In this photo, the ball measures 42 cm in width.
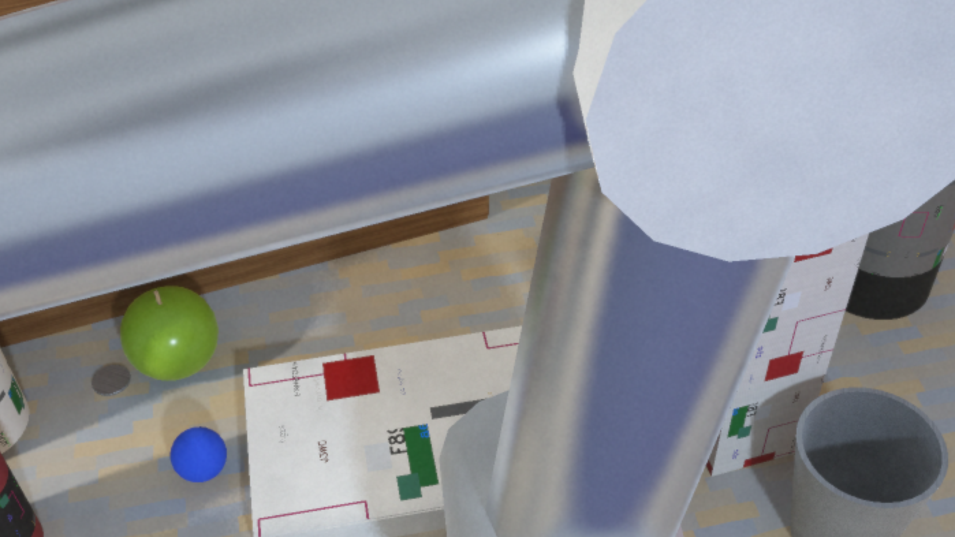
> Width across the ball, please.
It looks closer to 3.1 cm, so I'd double-check that 42 cm.
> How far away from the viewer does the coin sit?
I'd say 73.5 cm.
